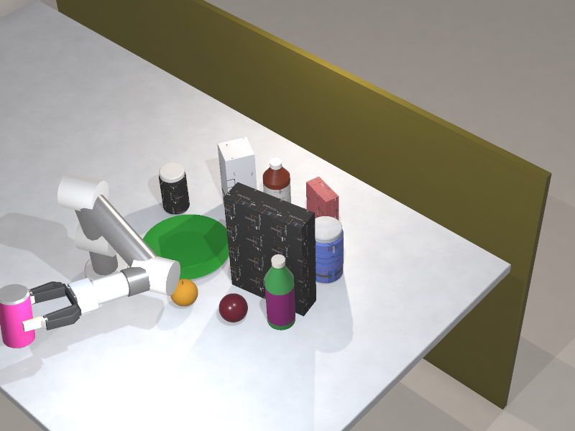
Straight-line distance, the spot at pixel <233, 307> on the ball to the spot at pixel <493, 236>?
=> 0.71 metres
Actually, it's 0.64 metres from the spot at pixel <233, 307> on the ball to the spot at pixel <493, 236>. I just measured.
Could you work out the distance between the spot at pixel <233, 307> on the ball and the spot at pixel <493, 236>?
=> 0.64 metres
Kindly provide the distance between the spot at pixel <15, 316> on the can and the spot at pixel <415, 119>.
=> 0.98 metres
